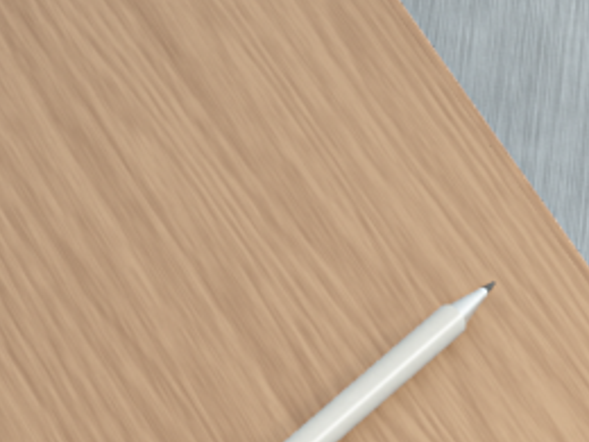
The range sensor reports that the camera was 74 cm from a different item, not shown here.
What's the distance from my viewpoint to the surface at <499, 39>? 218 cm
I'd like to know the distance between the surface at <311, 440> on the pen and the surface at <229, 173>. 9.6 cm
